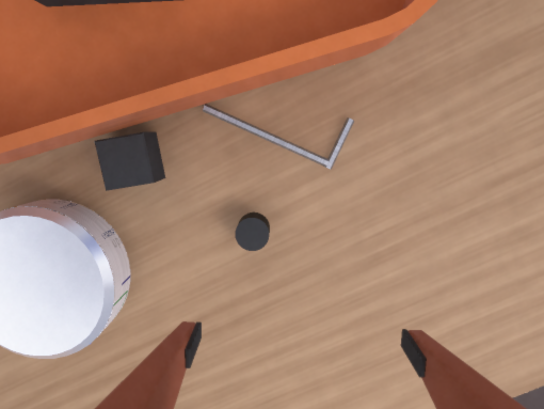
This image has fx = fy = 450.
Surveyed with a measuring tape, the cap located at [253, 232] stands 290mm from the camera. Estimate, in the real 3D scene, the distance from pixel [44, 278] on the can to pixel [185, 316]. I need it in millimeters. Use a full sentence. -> Taking depth into account, pixel [44, 278] on the can and pixel [185, 316] are 98mm apart.
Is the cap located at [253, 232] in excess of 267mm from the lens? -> yes
